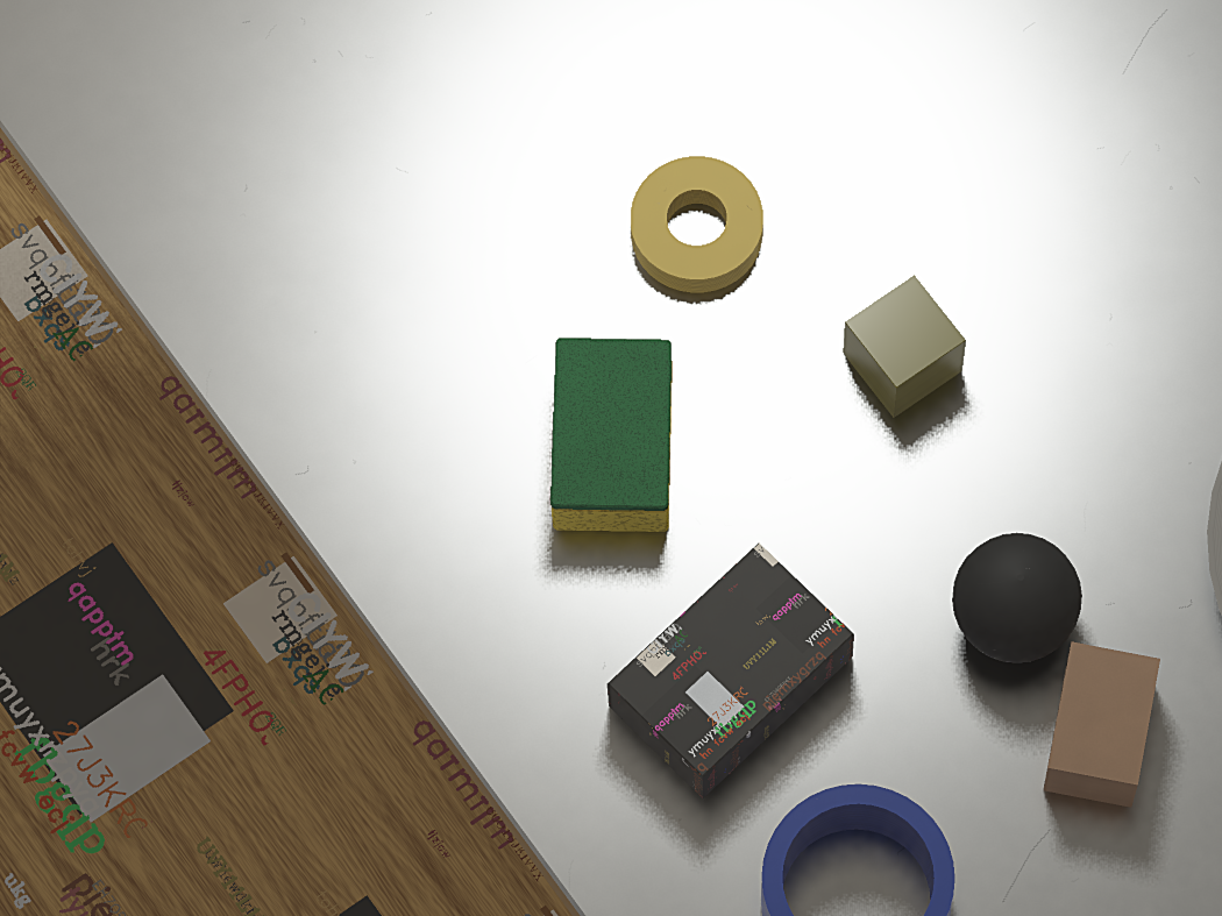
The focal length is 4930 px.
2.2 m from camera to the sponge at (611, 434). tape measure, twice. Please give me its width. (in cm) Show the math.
Depth ≈ 220.0 cm, as given
Opposite edges: (553, 433), (670, 436)
Span in the image = sqrt((670 - 553)^2 + (436 - 433)^2) = 117 px
Actual span = depth * span in the image / focal length = 220.0 * 117 / 4930 = 5.2 cm
